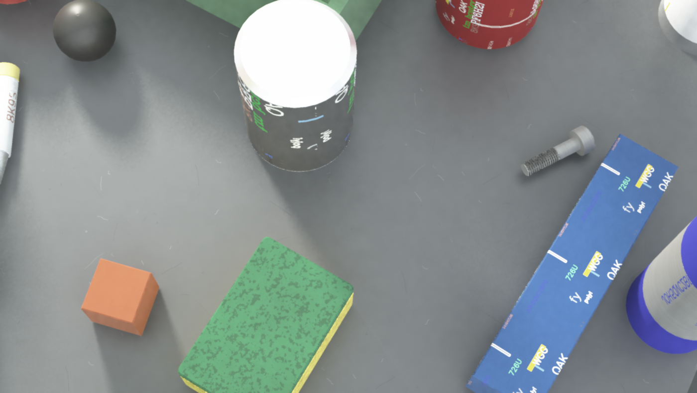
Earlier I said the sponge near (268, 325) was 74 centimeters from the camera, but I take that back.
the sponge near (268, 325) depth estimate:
64.4 centimeters.
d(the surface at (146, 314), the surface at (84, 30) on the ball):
19.8 centimeters.
